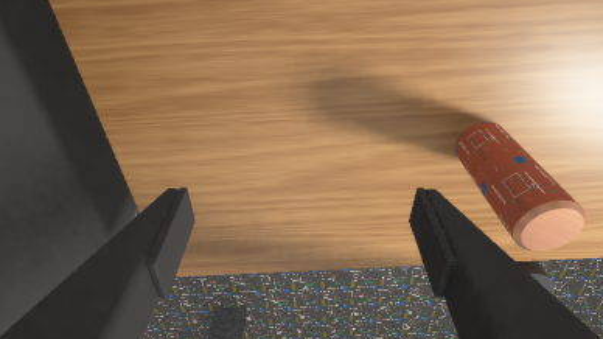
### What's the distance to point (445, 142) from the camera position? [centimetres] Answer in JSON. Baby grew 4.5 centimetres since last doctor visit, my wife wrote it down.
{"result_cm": 37.4}

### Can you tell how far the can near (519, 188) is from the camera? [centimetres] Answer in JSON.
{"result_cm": 27.5}

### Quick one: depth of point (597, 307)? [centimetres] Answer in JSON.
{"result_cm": 207.1}

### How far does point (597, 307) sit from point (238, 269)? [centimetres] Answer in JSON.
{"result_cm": 253.3}

